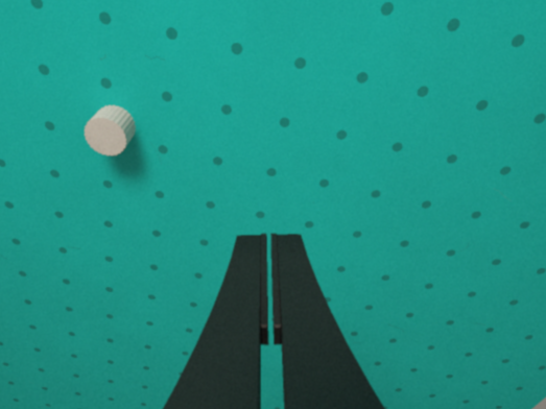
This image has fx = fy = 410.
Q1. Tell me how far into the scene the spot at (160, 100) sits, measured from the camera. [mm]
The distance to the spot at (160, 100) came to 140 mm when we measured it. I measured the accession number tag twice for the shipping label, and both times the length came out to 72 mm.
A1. 140 mm

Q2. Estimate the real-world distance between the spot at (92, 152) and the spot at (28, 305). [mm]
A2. 105 mm

